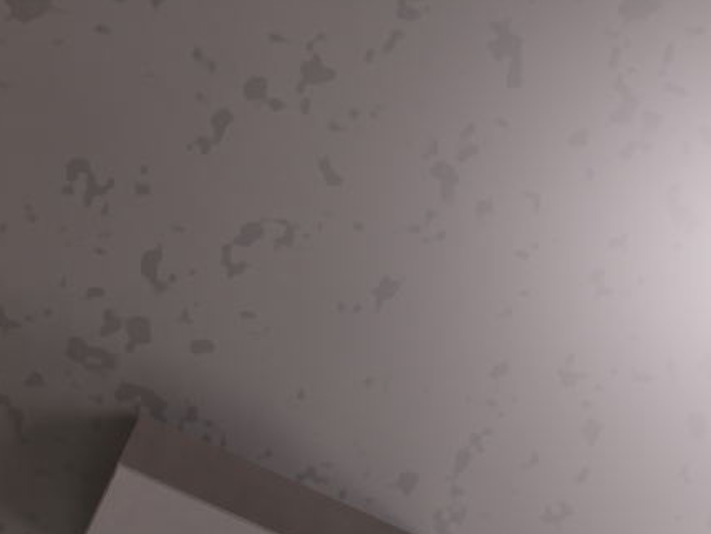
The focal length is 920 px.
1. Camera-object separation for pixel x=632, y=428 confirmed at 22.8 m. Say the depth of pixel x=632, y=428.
About 22.8 cm, going by the photo. Is 22.8 m a typo?
